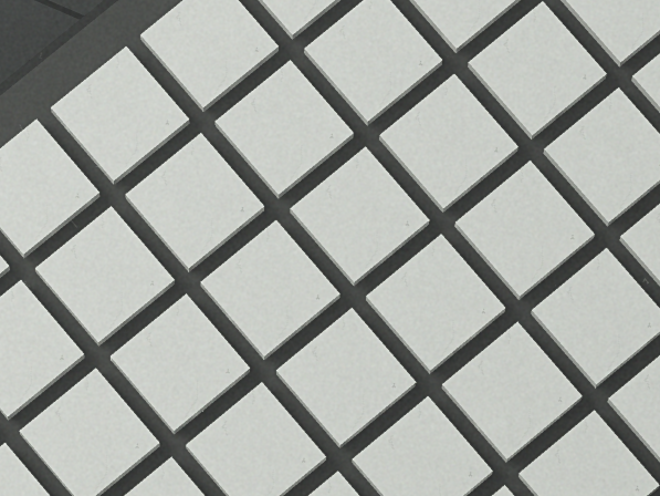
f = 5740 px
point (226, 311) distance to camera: 927 millimetres
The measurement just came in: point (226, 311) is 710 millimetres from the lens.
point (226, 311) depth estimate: 710 millimetres
